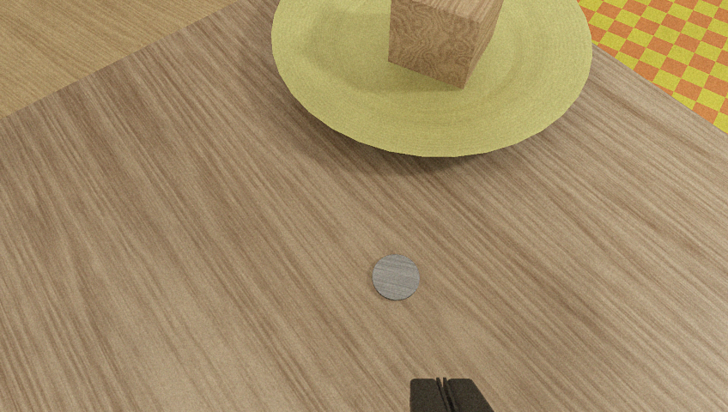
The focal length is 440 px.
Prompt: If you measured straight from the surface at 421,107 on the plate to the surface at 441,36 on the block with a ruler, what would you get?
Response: 1.5 inches

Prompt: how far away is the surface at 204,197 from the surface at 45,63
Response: 55 inches

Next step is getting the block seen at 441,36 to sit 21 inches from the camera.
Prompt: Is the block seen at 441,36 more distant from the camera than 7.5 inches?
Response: yes

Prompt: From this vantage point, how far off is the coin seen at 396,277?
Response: 8.1 inches

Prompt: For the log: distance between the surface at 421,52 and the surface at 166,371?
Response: 8 inches

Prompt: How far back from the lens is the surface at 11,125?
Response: 9.9 inches

